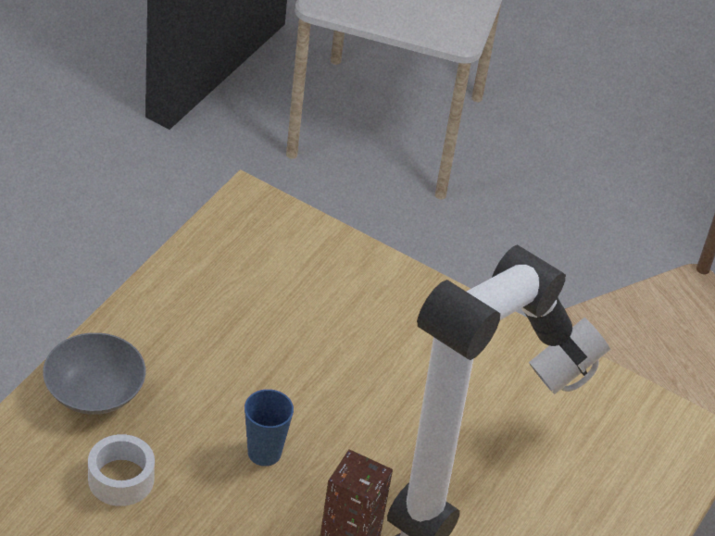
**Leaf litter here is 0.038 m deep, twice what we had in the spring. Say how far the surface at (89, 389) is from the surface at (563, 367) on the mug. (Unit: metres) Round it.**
That's roughly 0.8 m.

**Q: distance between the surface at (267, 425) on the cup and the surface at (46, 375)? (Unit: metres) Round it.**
About 0.4 m.

